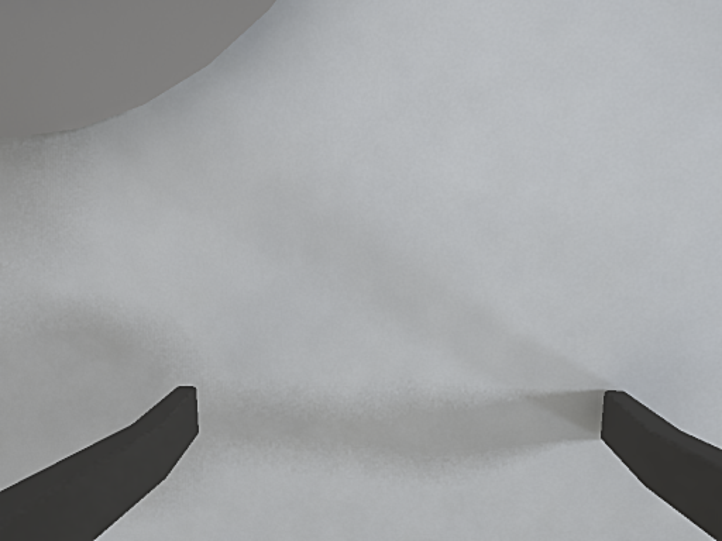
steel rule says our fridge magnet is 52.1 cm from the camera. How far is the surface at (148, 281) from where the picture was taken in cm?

It's 14.9 cm away.

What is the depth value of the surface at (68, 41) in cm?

The surface at (68, 41) sits about 12.5 cm away.

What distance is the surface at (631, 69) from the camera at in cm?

Roughly 11.6 cm from the viewpoint.

